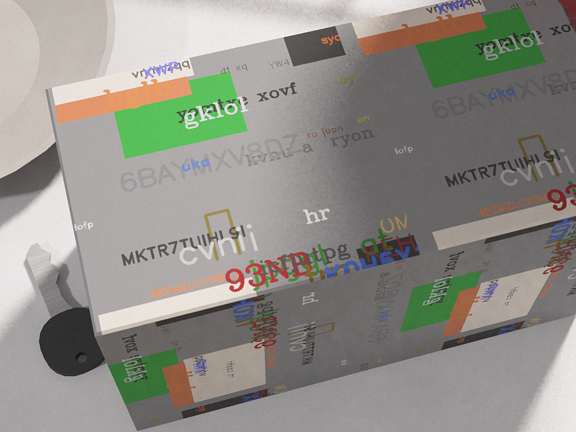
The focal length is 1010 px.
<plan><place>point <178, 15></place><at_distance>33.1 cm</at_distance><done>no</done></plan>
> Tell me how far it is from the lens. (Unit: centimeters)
42.6
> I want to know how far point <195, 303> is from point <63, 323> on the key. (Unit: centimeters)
10.6
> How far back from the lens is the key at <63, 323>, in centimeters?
35.8
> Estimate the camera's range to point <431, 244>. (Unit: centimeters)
27.7
